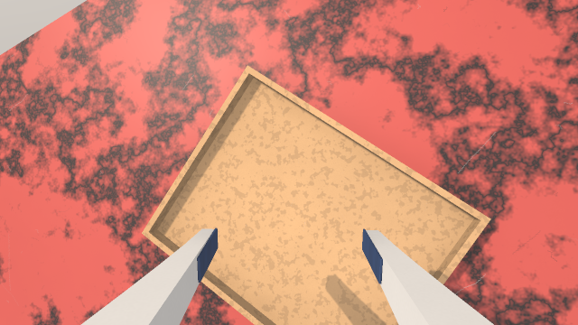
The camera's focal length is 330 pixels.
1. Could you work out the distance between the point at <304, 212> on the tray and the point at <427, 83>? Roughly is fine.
4 inches.
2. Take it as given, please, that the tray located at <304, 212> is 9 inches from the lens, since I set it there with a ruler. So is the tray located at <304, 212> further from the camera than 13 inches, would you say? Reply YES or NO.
NO.
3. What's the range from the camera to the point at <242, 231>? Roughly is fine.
9 inches.
